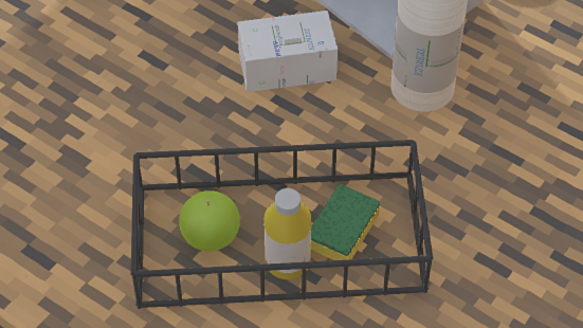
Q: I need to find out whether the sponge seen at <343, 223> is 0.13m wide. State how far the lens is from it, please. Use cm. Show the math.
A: True size: about 6.3 cm
Endpoints: (322, 211), (364, 237)
Size in the image = sqrt((364 - 322)^2 + (237 - 211)^2) = 49 px
Focal length: about 1350 px
Distance from the camera = focal length * true size / size in the image = 1350 * 6.3 / 49 = 173.6 cm
